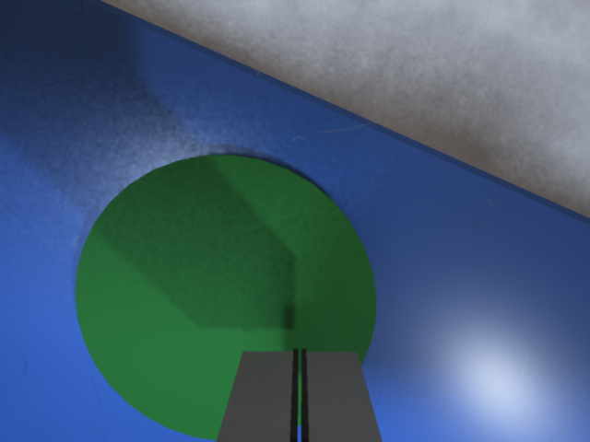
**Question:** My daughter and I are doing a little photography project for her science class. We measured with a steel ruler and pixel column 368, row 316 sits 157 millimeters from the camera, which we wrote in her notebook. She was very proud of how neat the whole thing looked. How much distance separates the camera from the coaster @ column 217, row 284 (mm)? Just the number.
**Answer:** 156

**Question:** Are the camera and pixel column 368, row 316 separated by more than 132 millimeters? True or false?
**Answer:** true

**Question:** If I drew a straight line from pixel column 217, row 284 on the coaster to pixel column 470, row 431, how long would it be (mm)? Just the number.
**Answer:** 121

